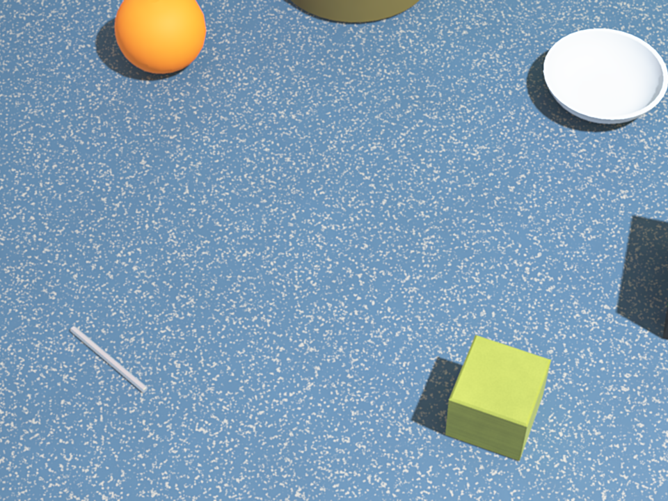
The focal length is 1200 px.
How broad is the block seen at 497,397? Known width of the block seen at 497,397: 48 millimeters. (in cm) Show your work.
Physical size = 4.8 cm (from the question)
Answer: 4.8 cm
